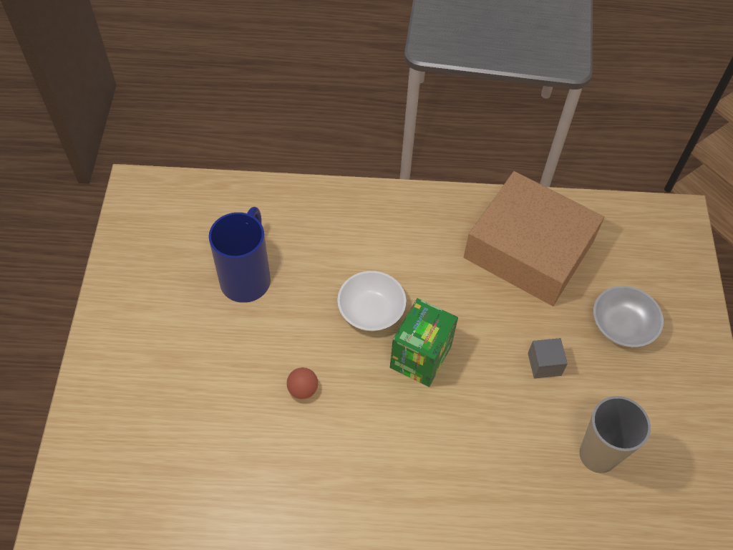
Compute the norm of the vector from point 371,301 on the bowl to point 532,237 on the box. 9.2 inches.
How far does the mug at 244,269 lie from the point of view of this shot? 43.4 inches.
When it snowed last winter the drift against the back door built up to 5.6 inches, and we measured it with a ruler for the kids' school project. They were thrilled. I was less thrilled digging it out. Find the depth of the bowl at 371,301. 46.2 inches.
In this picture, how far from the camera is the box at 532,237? 45.8 inches.
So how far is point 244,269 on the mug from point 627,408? 19.5 inches.
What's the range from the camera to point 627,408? 39.7 inches.
